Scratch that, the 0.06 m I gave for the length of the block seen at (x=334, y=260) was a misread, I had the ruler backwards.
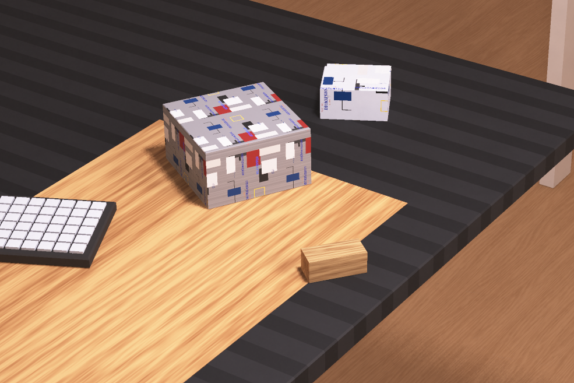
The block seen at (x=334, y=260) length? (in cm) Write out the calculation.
Depth: about 186.2 cm
Edge pixels: (301, 266), (367, 254)
Size in pixels = sqrt((367 - 301)^2 + (266 - 254)^2) = 67 px
Focal length: about 1650 px
Actual size = depth * size in pixels / focal length = 186.2 * 67 / 1650 = 7.6 cm
